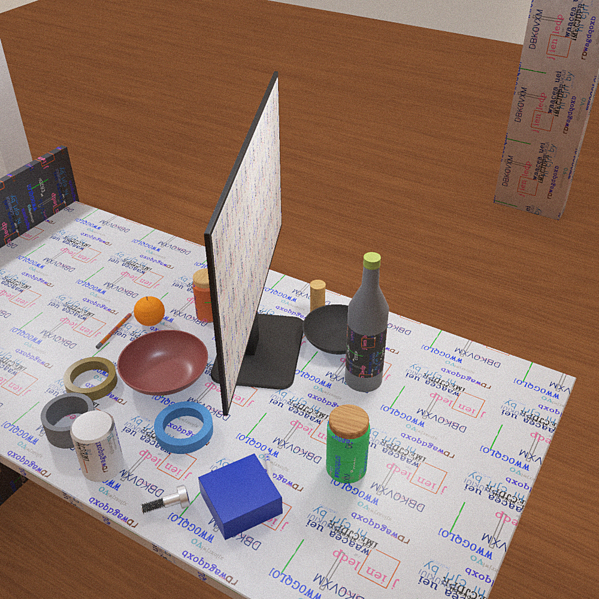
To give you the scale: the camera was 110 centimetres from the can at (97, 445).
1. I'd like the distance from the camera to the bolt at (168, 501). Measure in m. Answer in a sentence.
The range from the camera to the bolt at (168, 501) is 1.098 m.
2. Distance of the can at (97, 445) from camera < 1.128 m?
Yes
